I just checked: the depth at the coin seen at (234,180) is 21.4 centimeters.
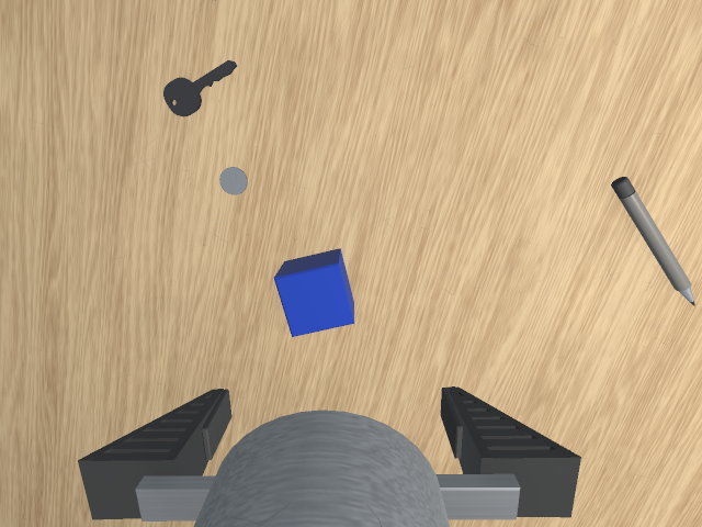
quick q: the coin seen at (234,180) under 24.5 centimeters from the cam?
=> yep
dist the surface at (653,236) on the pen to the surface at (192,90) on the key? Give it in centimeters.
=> It comes to 26.2 centimeters.
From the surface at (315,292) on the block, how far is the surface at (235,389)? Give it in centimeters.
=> 10.3 centimeters
